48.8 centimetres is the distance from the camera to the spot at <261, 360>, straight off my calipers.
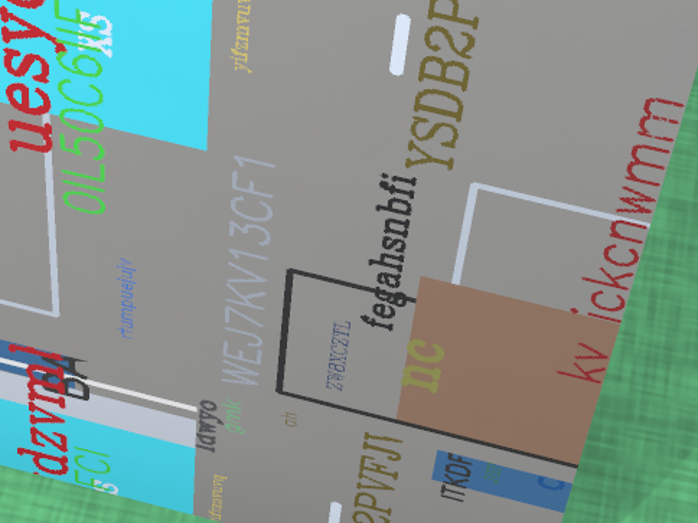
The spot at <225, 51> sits 41.1 centimetres from the camera.
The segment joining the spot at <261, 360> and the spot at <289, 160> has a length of 7.2 centimetres.
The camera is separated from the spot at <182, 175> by 44.3 centimetres.
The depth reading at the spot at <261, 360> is 48.8 centimetres.
